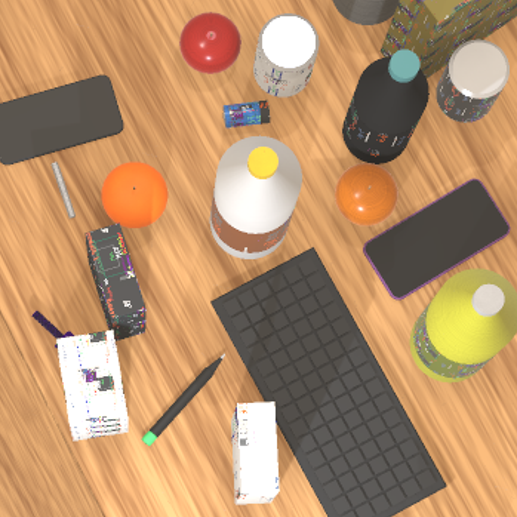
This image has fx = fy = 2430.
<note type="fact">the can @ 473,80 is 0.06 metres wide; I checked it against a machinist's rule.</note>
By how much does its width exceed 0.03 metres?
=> That comes to 0.03 metres.
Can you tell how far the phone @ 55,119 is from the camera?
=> The camera is 2.64 metres from the phone @ 55,119.
